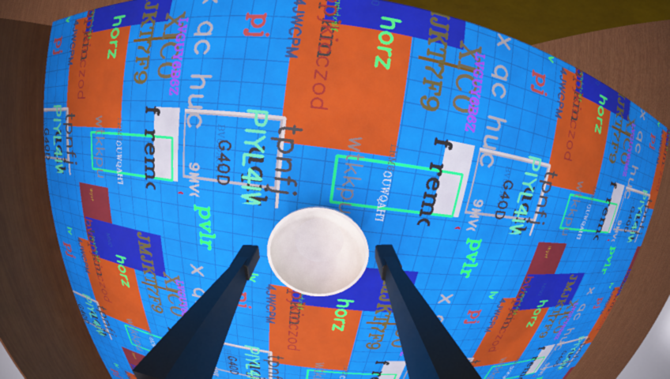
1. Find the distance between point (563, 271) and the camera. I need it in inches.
13.2
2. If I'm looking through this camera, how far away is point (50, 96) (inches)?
10.1
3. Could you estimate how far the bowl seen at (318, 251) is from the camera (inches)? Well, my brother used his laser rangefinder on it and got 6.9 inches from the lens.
6.9
